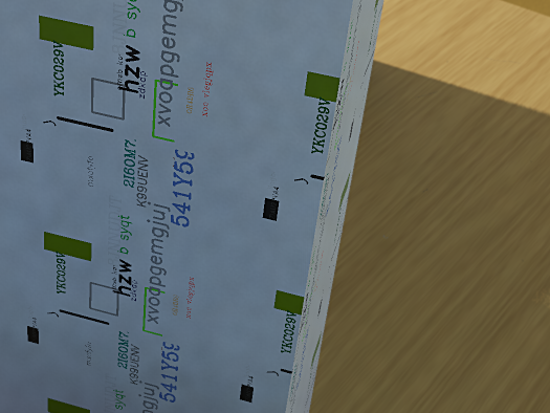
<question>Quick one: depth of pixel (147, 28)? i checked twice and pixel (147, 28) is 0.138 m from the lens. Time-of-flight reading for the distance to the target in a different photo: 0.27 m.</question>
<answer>0.138 m.</answer>
